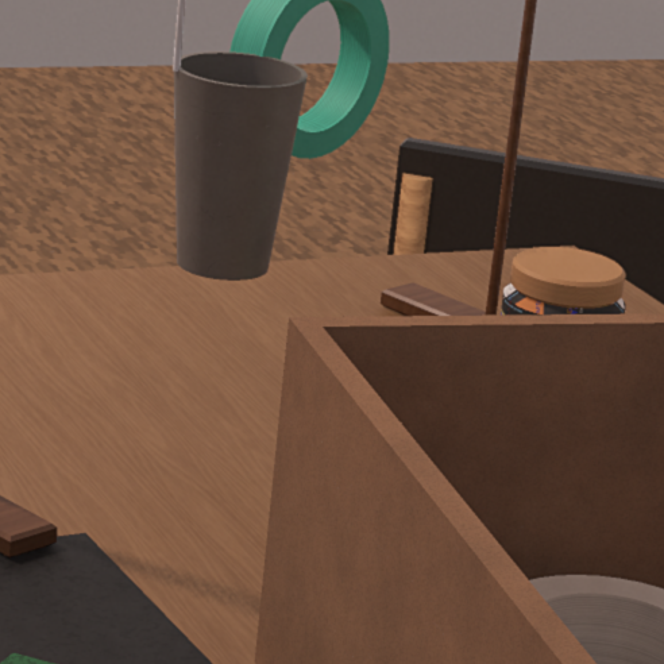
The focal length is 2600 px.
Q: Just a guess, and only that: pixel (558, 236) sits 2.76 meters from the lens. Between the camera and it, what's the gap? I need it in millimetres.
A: 2374
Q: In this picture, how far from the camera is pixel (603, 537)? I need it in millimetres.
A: 1220
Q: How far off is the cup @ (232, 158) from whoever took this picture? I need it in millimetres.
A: 1366
